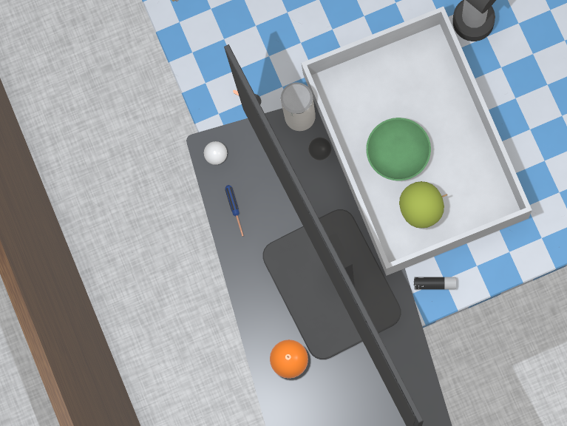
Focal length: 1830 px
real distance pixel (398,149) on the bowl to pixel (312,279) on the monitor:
1 ft.
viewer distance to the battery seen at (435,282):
10 ft.
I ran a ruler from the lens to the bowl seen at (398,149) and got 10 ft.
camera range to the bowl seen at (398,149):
10 ft.
